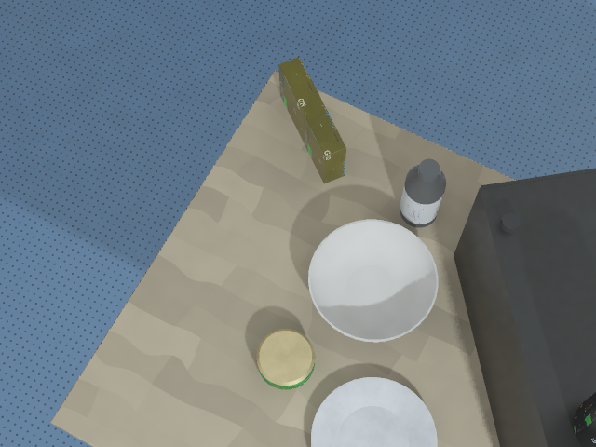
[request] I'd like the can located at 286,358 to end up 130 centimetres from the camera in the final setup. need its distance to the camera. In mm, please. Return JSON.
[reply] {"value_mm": 1356}
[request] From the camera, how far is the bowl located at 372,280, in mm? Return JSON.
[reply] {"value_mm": 1434}
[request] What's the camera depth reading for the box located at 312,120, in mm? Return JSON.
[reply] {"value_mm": 1439}
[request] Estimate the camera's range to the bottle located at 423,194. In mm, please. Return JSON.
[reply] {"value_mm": 1371}
